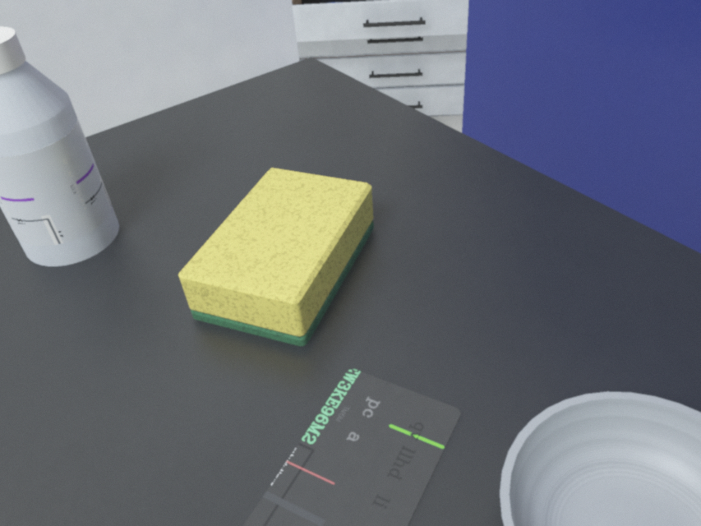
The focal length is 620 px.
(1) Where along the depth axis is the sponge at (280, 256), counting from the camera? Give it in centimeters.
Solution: 29.8 cm
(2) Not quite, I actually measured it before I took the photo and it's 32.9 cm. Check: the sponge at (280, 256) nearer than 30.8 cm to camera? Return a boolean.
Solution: False
